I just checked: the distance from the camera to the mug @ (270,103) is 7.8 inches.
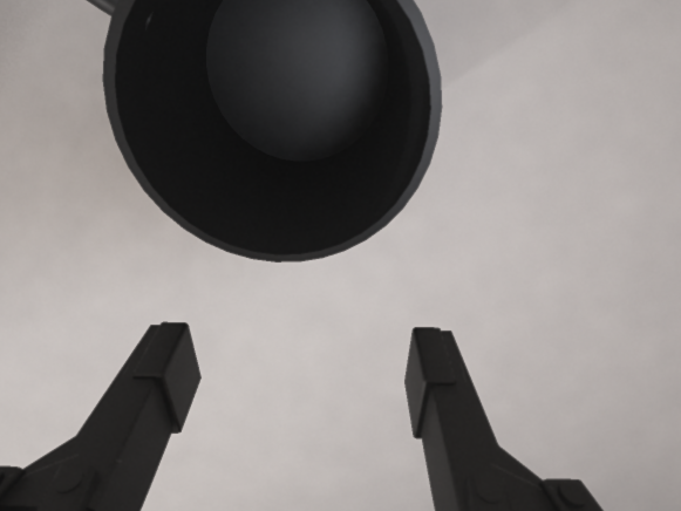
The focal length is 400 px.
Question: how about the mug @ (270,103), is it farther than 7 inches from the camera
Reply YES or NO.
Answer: YES

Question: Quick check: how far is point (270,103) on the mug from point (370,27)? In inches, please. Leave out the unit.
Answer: 2.3

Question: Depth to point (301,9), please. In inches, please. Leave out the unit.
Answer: 7

